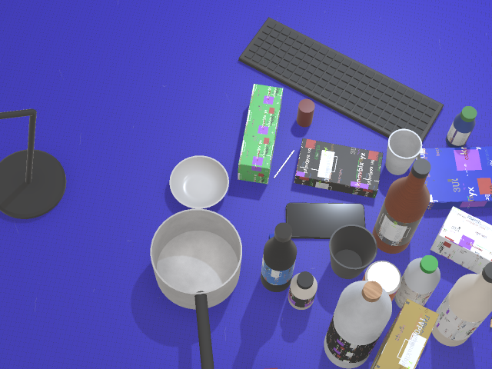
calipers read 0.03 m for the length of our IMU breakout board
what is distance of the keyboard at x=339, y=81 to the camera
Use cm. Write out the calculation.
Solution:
Actual span ~ 43.1 cm
Edge pixels: (253, 39), (430, 128)
Span in the image = sqrt((430 - 253)**2 + (128 - 39)**2) = 198 px
Focal length ~ 880 px
Depth = focal length * actual span / span in the image = 880 * 43.1 / 198 = 191.6 cm
